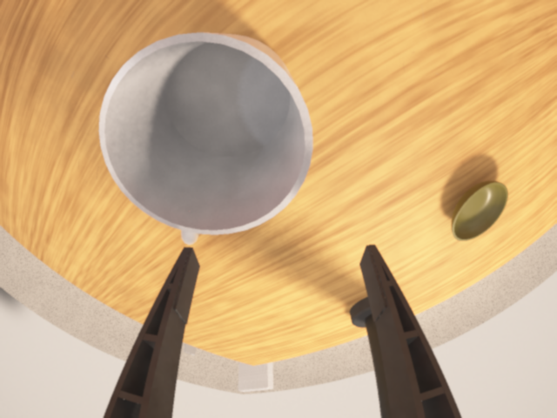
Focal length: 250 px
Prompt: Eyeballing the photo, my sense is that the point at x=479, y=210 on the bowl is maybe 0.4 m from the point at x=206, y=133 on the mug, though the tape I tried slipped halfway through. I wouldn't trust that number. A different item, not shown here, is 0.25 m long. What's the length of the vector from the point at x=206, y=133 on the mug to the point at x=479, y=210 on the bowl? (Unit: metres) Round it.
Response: 0.29 m.

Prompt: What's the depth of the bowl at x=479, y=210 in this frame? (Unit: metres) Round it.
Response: 0.22 m.

